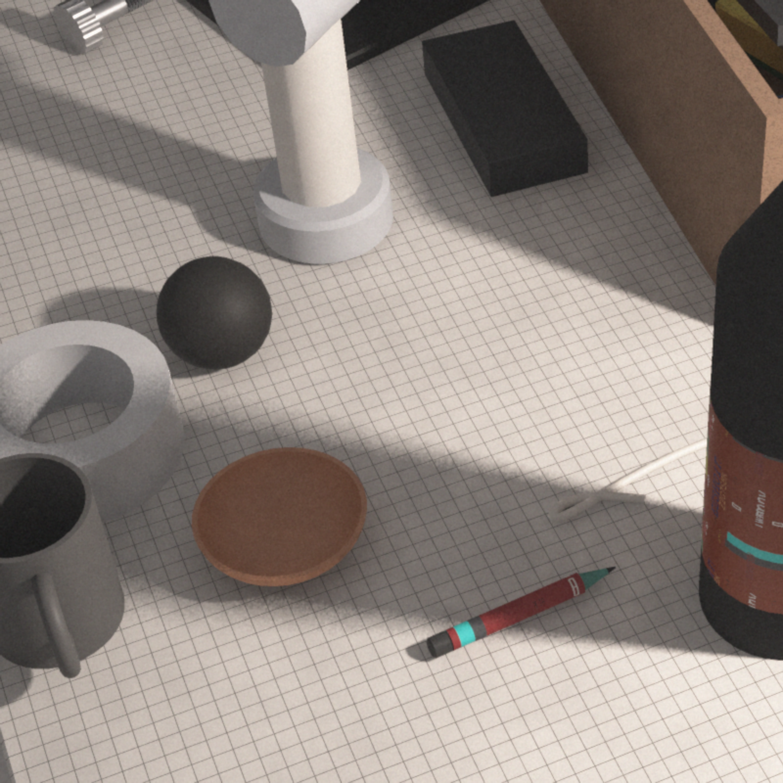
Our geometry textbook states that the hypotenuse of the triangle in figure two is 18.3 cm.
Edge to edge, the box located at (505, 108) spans 7.4 cm.
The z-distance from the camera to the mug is 91.2 cm.
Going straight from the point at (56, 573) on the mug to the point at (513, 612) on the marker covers 23 cm.
